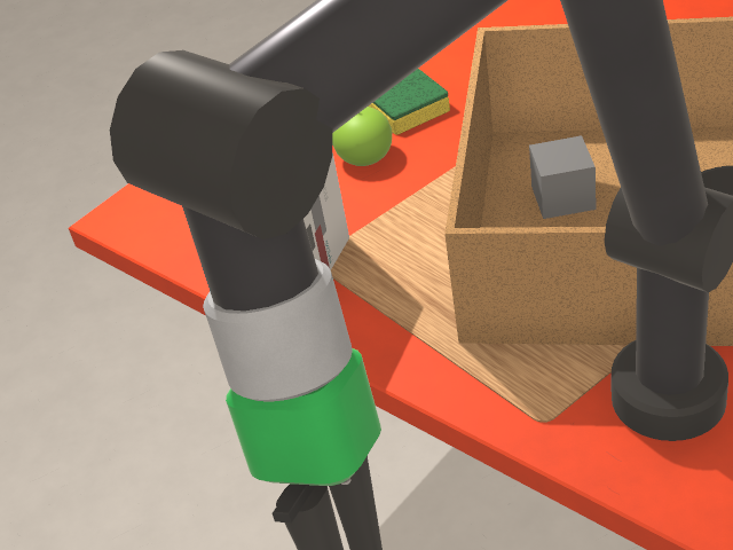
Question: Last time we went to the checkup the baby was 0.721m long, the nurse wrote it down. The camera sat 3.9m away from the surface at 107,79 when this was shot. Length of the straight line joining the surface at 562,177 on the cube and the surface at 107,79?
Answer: 2.694m.

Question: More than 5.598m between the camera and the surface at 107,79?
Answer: No.

